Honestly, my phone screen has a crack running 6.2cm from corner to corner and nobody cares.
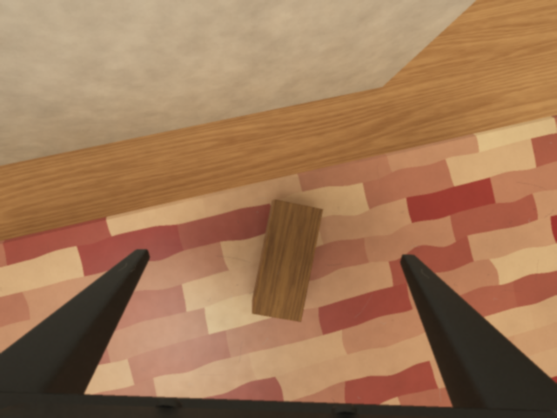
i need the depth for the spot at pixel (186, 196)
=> Approximately 78.6cm.
